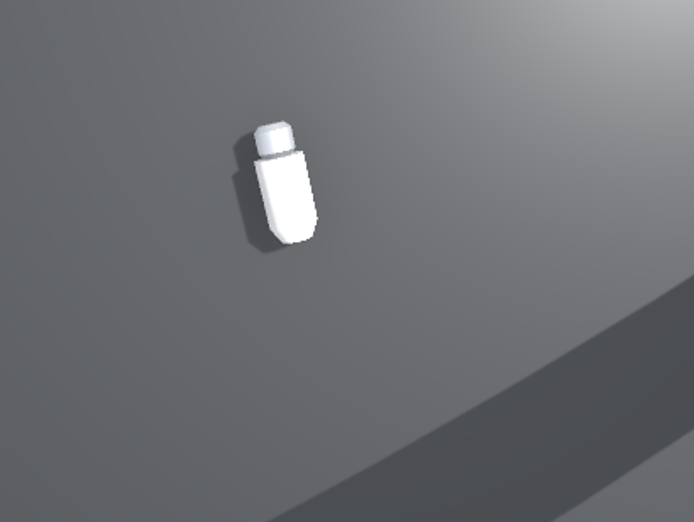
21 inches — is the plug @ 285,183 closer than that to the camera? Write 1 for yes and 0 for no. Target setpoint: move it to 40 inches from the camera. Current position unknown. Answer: 1
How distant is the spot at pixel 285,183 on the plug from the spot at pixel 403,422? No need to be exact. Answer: roughly 5 inches
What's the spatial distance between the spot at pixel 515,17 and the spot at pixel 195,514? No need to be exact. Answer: roughly 11 inches
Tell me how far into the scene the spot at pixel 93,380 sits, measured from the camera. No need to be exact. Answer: roughly 13 inches
